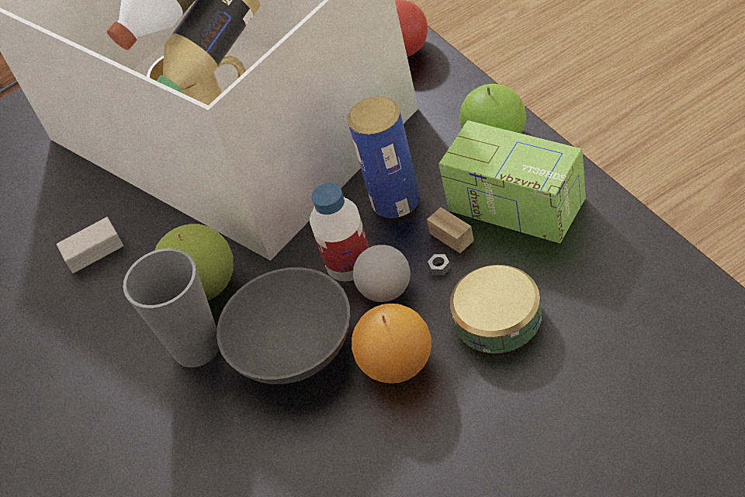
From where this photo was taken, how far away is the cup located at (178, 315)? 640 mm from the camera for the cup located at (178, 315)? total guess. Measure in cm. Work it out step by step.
True size: about 6.2 cm
Opposite edges: (151, 328), (202, 287)
Size in the image = sqrt((202 - 151)^2 + (328 - 287)^2) = 65 px
Focal length: about 1120 px
Distance = focal length * true size / size in the image = 1120 * 6.2 / 65 = 106.8 cm
